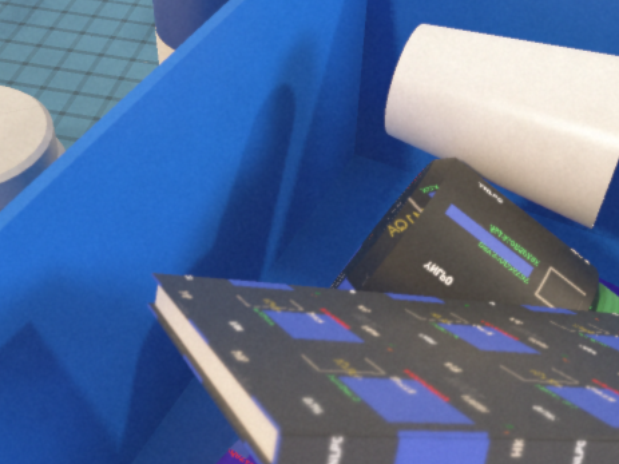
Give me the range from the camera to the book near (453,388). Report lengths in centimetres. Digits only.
19.3
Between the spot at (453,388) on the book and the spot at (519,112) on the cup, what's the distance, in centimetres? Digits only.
17.2
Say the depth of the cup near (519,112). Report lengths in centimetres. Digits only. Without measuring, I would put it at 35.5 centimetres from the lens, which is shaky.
33.8
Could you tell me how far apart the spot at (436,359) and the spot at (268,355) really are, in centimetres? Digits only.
4.5
